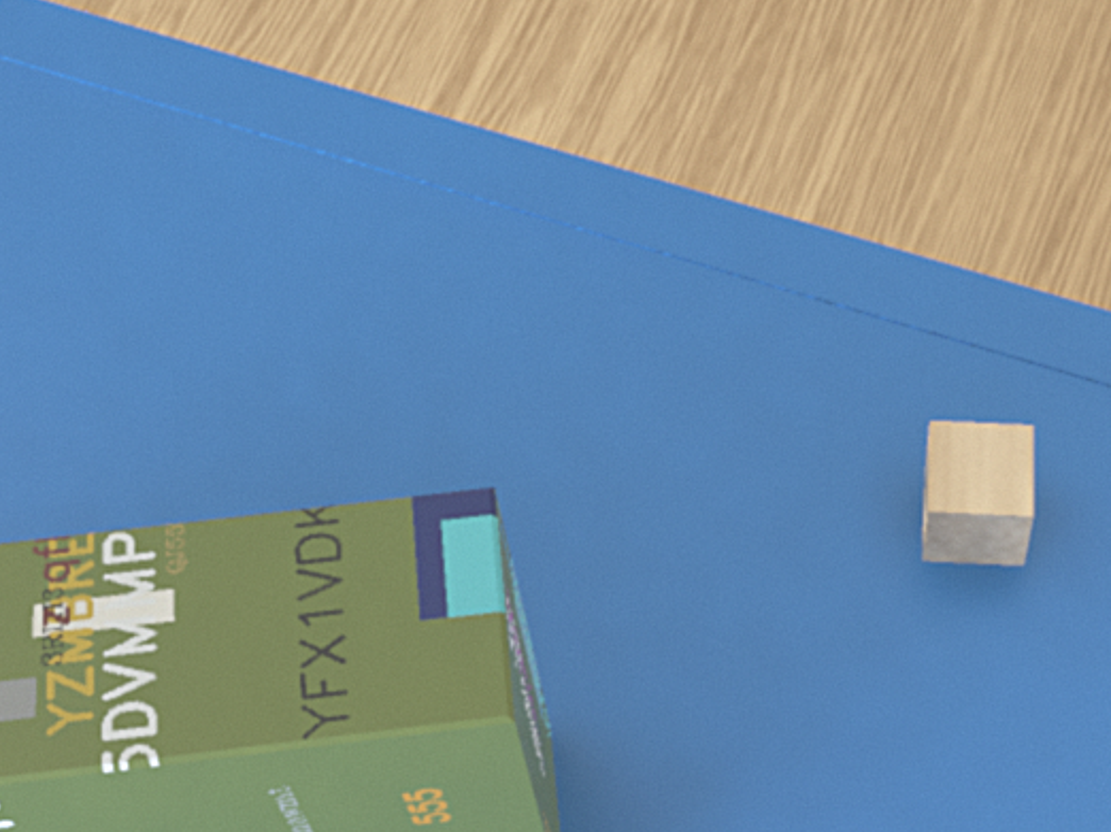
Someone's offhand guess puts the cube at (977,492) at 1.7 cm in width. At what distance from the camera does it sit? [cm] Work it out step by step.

True span ≈ 1.9 cm
Opposite edges: (923, 490), (1032, 495)
Span in the image = sqrt((1032 - 923)^2 + (495 - 490)^2) = 109 px
Focal length ≈ 2290 px
Distance from the camera = focal length * true span / span in the image = 2290 * 1.9 / 109 = 39.9 cm
